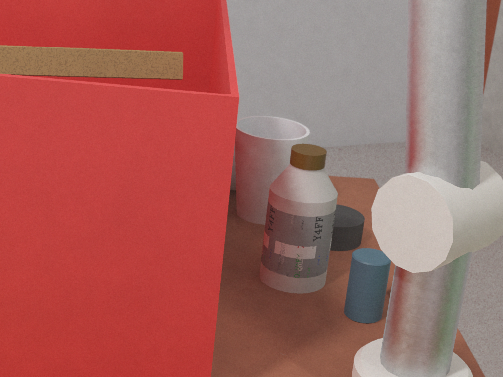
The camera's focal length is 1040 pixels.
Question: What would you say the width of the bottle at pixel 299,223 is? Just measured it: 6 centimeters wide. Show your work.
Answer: True size = 6.0 cm (from the question)
There's nothing to calculate: the width is 6.0 cm.
